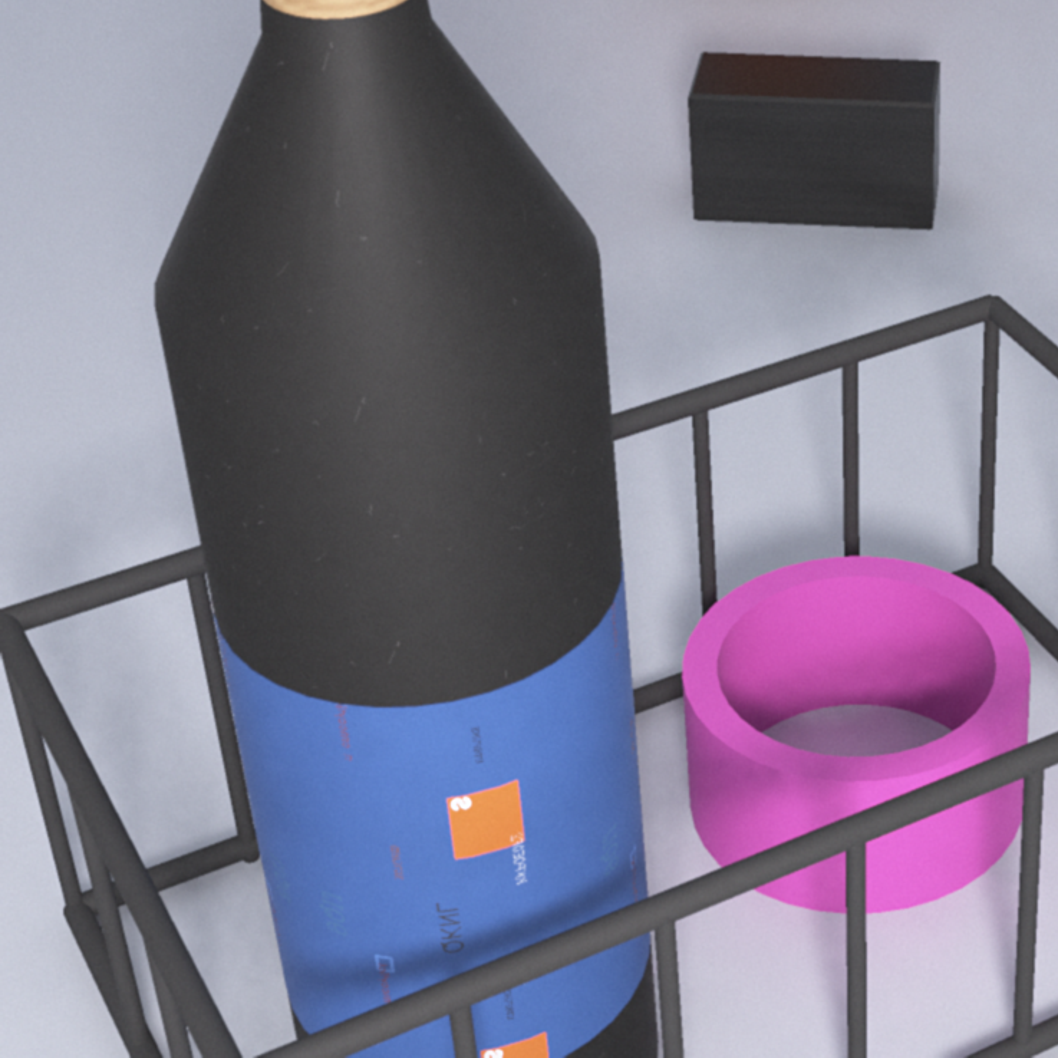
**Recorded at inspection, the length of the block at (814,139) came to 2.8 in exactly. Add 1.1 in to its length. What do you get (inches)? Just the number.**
3.9

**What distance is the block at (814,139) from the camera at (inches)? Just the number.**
29.5

